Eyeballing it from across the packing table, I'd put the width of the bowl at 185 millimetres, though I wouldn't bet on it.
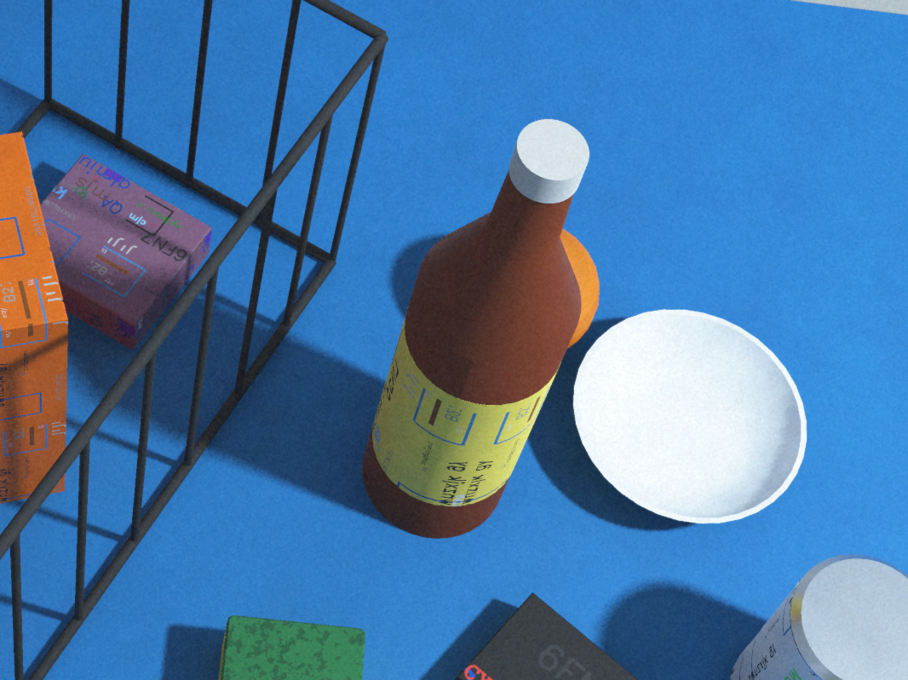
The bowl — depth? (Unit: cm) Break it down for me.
True size ≈ 12.8 cm
Endpoints: (581, 362), (797, 470)
Apparent size = √((797 − 581)² + (470 − 362)²) = 241 px
Focal length ≈ 2050 px
Depth = focal length × true size ÷ apparent size = 2050 × 12.8 ÷ 241 = 108.9 cm
